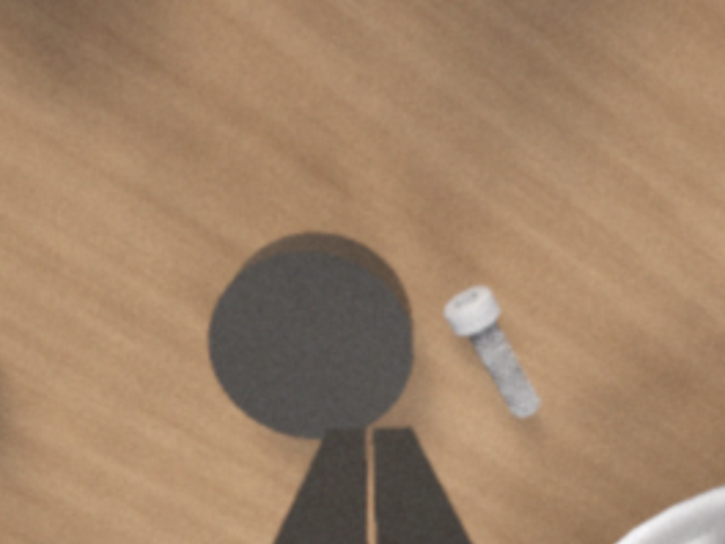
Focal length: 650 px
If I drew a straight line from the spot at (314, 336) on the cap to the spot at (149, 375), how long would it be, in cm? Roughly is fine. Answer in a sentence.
The straight-line distance between the spot at (314, 336) on the cap and the spot at (149, 375) is 7cm.
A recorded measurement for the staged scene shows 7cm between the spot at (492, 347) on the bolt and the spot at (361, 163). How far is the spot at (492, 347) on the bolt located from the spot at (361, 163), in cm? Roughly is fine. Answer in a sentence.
A straight line from the spot at (492, 347) on the bolt to the spot at (361, 163) would be 7cm long.
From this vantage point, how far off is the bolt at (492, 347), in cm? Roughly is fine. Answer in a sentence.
The depth of the bolt at (492, 347) is 20cm.
